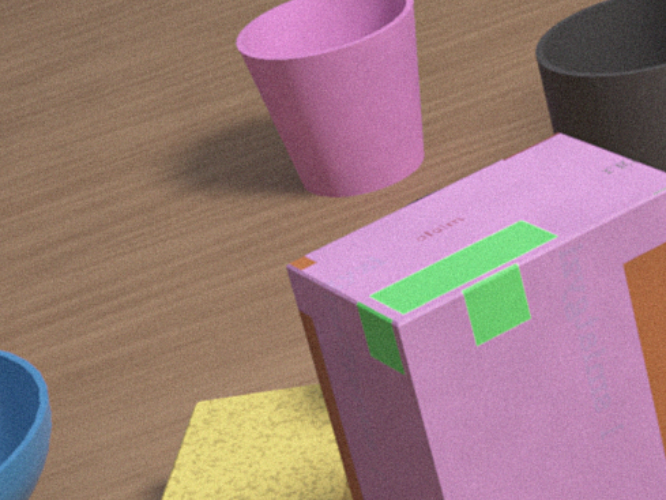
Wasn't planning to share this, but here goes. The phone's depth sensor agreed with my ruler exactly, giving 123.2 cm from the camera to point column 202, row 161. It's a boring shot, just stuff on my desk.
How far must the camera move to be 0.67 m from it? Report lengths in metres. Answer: 0.562 m
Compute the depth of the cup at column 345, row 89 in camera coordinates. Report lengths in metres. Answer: 1.117 m
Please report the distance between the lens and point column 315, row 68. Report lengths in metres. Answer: 1.111 m
